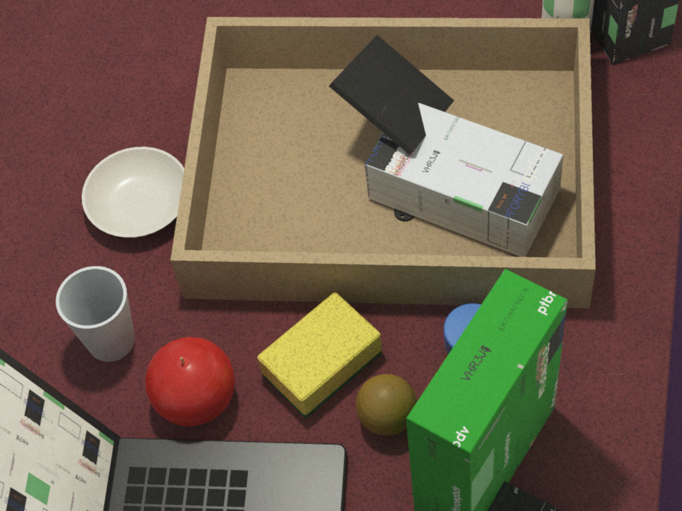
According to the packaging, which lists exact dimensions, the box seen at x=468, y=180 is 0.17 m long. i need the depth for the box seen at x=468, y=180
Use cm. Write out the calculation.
Real size ≈ 17.0 cm, as given
Endpoints: (377, 142), (549, 208)
Size in the image = √((549 − 377)² + (208 − 142)²) = 184 px
Focal length ≈ 1440 px
Depth = focal length × real size / size in the image = 1440 × 17.0 / 184 = 133.0 cm
